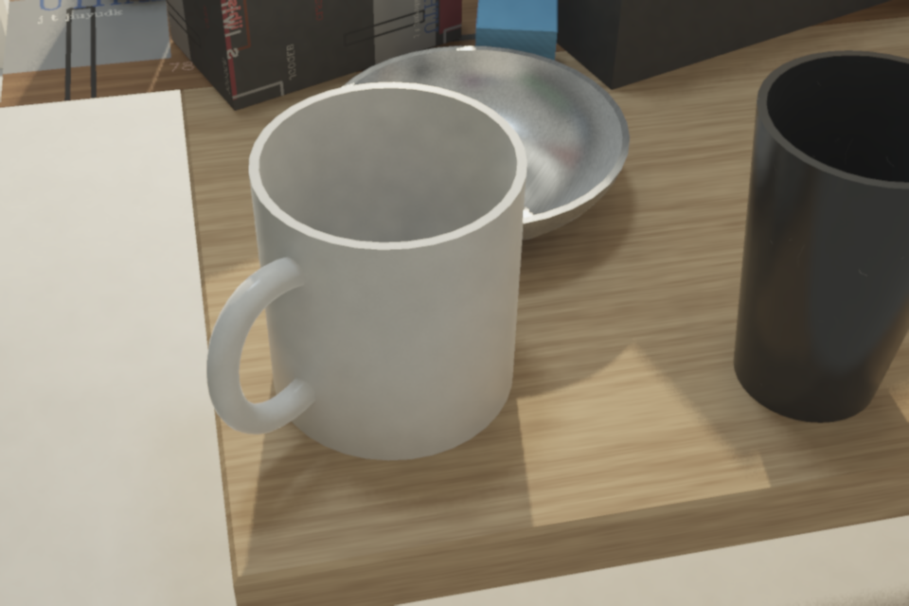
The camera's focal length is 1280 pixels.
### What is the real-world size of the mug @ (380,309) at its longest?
About 12.7 centimeters

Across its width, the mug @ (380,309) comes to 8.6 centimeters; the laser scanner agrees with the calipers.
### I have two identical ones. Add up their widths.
17.2 centimeters

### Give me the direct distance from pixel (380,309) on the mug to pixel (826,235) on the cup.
About 13.6 centimeters

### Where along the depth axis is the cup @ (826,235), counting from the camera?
About 38.6 centimeters

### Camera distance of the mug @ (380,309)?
About 38.7 centimeters

